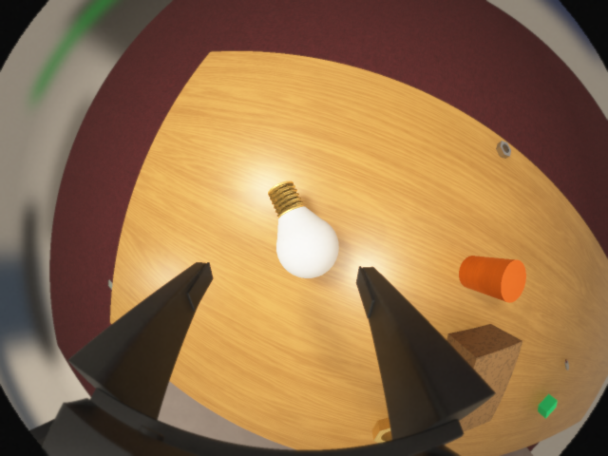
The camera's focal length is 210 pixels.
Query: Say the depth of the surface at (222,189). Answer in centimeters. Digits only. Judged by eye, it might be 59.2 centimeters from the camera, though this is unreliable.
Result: 22.3
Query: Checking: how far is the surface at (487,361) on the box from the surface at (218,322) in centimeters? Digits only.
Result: 28.5
